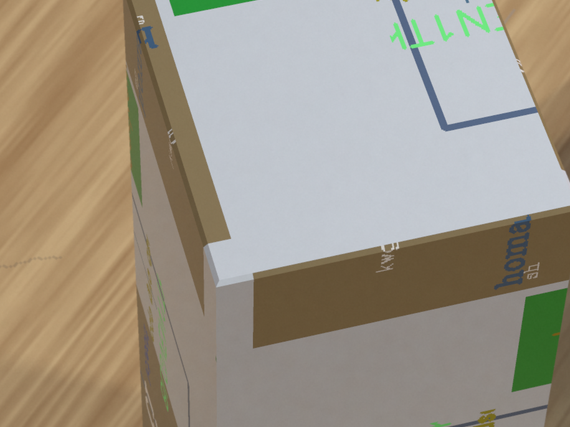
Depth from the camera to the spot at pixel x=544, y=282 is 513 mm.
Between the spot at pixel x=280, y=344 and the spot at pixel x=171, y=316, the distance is 54 mm.
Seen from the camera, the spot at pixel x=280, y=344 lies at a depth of 506 mm.
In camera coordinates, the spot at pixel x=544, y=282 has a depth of 513 mm.
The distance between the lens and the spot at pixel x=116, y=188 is 740 mm.
